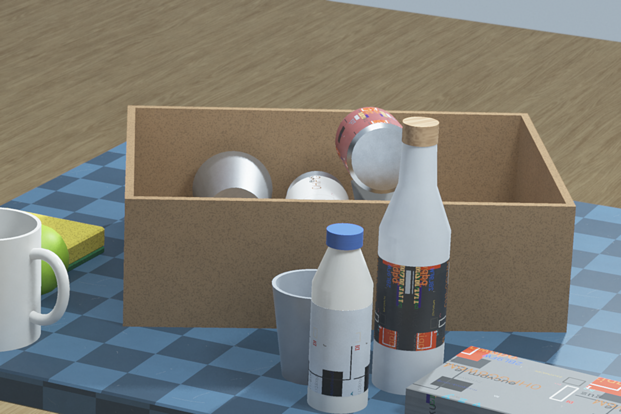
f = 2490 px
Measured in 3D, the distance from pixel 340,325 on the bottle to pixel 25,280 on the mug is 30 centimeters.
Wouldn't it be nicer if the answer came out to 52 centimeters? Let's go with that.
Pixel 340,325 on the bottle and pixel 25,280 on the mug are 30 centimeters apart.
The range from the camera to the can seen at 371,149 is 228 centimeters.
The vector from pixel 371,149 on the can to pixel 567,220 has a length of 20 centimeters.
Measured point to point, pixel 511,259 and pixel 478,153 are 29 centimeters apart.
